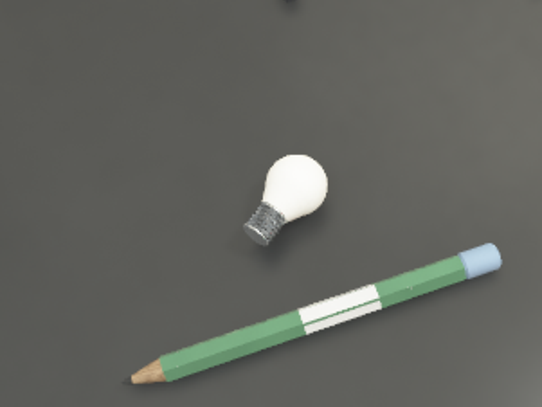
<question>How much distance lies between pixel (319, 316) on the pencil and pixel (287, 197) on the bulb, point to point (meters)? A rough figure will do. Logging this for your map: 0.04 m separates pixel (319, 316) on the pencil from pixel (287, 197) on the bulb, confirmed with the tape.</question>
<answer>0.04</answer>
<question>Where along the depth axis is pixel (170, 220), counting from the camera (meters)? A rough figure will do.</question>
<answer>0.28</answer>
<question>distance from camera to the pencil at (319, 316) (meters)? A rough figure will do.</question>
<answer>0.25</answer>
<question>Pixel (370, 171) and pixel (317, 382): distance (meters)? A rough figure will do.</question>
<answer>0.08</answer>
